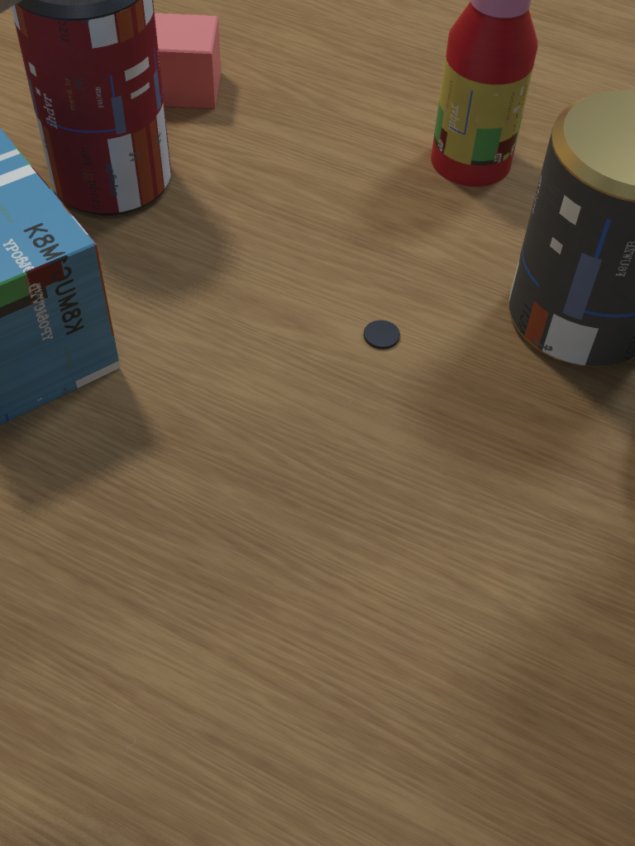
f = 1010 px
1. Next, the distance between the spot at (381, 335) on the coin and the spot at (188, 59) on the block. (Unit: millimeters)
Straight line: 213 millimeters.
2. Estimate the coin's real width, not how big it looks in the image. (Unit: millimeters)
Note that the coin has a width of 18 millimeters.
Based on your figure, 18 millimeters.
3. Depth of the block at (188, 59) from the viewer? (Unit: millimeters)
It's 597 millimeters away.
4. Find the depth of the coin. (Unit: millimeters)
513 millimeters from the camera.
